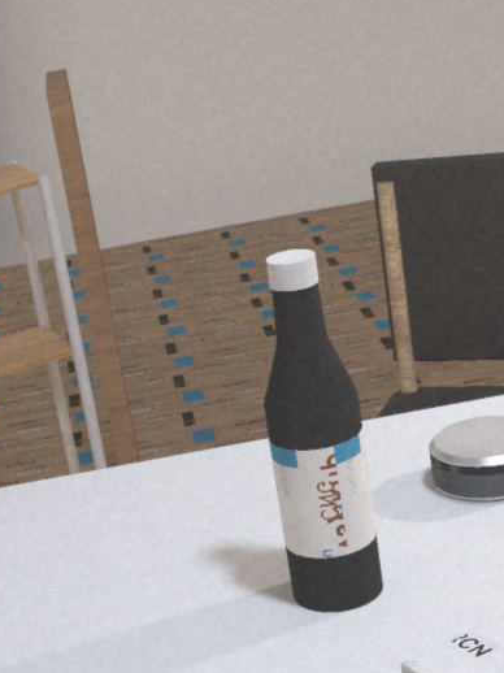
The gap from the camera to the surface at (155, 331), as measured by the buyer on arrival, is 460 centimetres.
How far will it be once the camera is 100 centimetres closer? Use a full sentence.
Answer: That comes to 360 centimetres.
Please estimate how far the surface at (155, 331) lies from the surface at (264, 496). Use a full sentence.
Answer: The direct distance between the surface at (155, 331) and the surface at (264, 496) works out to 345.2 centimetres.
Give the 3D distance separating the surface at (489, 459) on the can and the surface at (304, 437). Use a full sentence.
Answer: Measured point to point, the surface at (489, 459) on the can and the surface at (304, 437) are 20.1 centimetres apart.
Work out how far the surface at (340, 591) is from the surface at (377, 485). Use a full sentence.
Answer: The Euclidean distance from the surface at (340, 591) to the surface at (377, 485) measures 19 centimetres.
